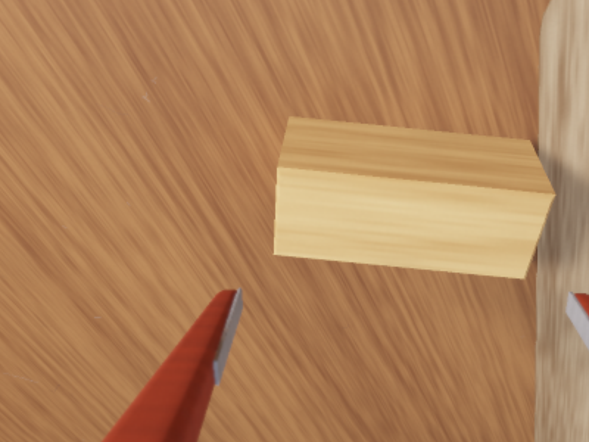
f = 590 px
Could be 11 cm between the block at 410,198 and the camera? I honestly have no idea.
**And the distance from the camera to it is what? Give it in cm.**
Roughly 14 cm from the viewpoint.

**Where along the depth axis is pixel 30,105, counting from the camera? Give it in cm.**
17 cm, roughly.

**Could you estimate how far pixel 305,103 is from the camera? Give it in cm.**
16 cm or so.

